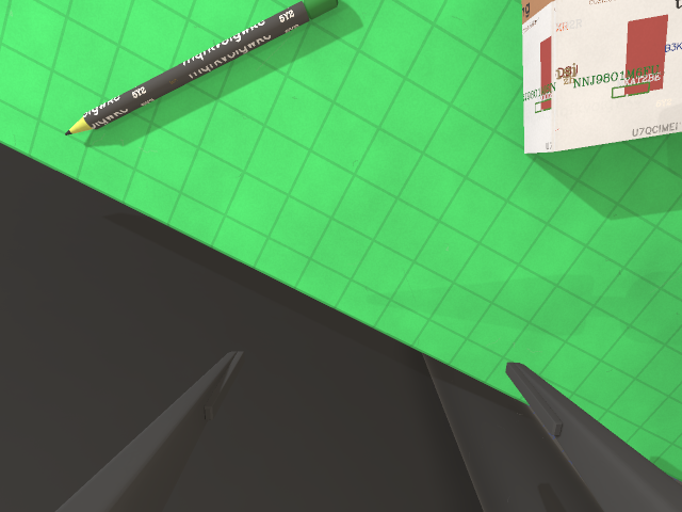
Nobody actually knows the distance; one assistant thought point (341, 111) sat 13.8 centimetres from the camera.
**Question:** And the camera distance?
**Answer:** 15.8 centimetres.

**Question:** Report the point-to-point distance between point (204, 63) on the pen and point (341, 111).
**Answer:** 6.2 centimetres.

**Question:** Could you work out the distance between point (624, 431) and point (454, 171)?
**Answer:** 18.4 centimetres.

